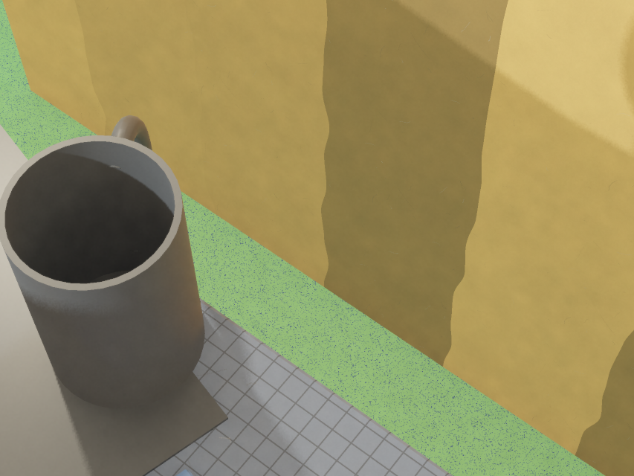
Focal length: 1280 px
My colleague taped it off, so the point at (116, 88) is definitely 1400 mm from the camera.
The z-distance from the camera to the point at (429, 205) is 1144 mm.
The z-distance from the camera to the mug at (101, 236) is 596 mm.
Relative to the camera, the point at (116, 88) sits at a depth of 1400 mm.
